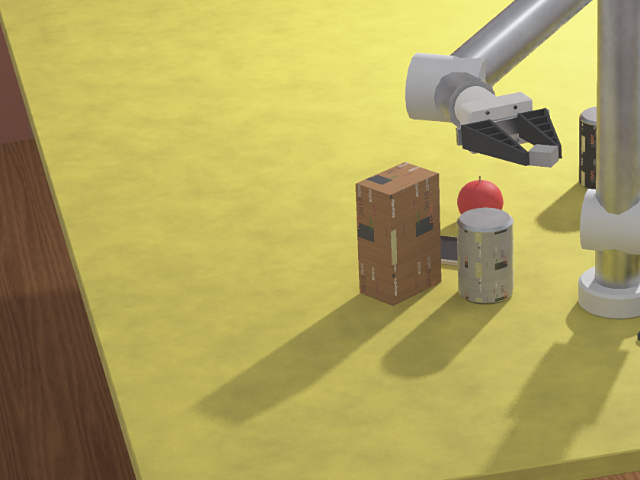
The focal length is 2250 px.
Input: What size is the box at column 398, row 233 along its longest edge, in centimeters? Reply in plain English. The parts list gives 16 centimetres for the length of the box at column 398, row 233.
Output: The span of the box at column 398, row 233 along its longest direction is 16 centimetres.
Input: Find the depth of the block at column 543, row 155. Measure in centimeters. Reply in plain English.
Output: The block at column 543, row 155 sits 217 centimetres from the camera.
